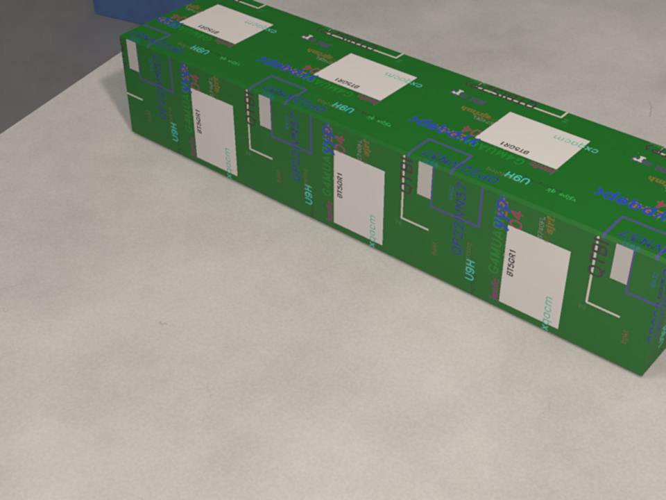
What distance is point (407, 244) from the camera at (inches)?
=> Approximately 11.5 in.
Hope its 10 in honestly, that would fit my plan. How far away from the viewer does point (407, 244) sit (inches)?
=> Approximately 11.5 in.
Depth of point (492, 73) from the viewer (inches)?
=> Approximately 15.2 in.
